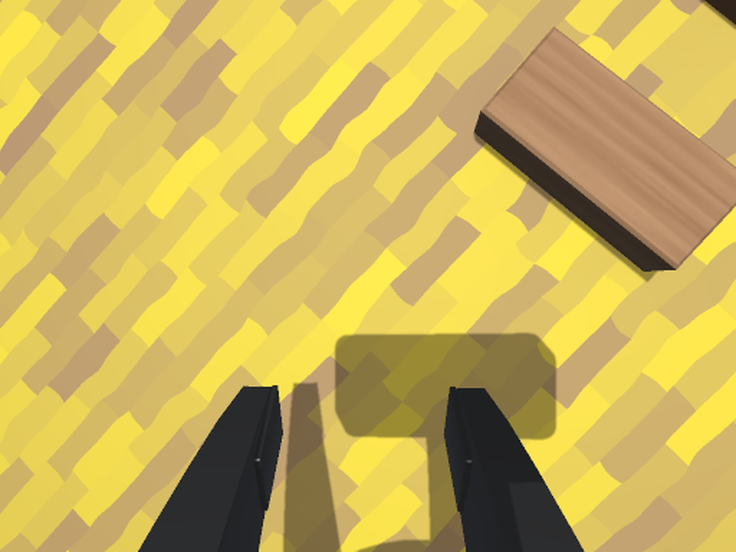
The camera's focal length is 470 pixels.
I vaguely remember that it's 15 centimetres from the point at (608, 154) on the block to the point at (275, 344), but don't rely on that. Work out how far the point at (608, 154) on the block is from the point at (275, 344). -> 11.7 centimetres.
